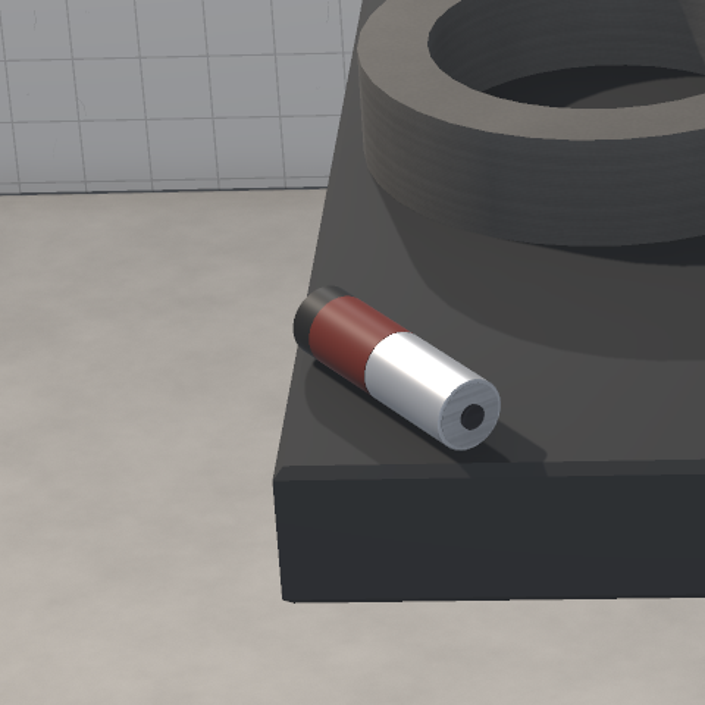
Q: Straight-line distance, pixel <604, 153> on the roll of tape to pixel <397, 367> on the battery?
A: They're about 8.3 cm apart.
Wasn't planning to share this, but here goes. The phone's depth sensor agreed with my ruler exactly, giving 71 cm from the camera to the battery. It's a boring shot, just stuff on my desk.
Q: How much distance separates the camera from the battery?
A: Based on your figure, 71 cm.
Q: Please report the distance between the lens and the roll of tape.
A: Depth: 76.8 cm.
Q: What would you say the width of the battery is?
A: 1.4 cm
